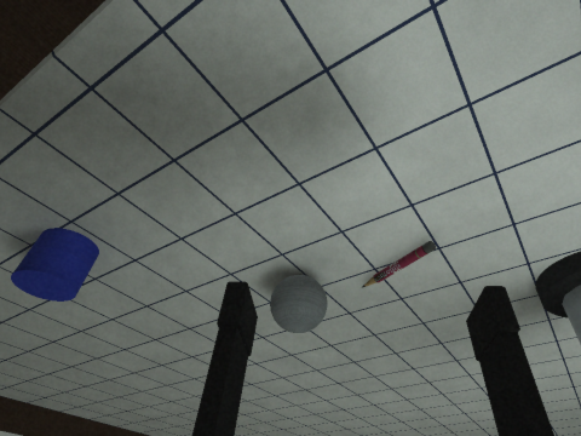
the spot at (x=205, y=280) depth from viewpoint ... 36.1 centimetres
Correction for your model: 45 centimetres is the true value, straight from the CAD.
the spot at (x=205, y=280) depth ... 45 centimetres
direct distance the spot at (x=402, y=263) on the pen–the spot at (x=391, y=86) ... 19.8 centimetres
